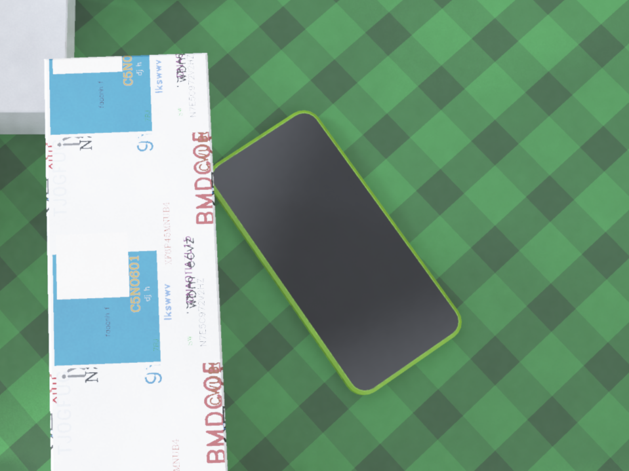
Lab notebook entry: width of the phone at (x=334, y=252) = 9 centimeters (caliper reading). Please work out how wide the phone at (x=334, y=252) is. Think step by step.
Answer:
Real size ≈ 9.0 cm (your figure)
There's nothing to calculate: the width is 9.0 cm.
